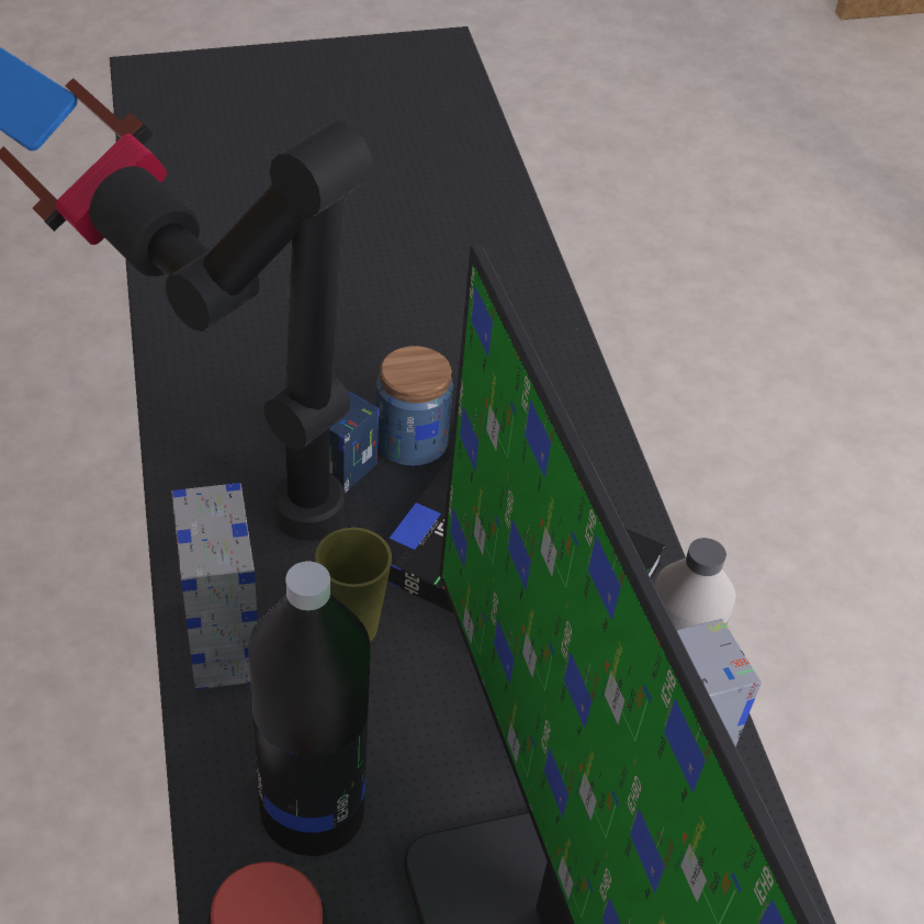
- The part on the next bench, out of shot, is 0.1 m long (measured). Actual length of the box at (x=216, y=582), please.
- 0.185 m
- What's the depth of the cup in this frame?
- 1.28 m
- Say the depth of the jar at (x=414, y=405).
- 1.375 m
